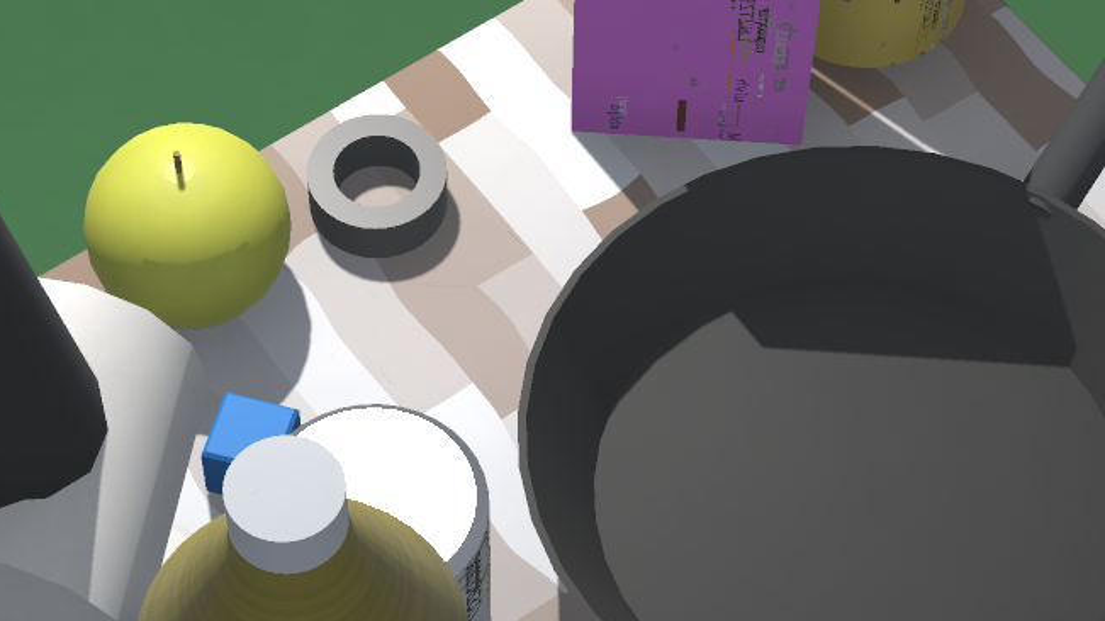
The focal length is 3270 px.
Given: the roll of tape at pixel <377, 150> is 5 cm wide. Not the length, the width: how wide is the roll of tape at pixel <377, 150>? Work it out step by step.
Real size ≈ 5.0 cm (as stated)
There's nothing to calculate: the width is 5.0 cm.
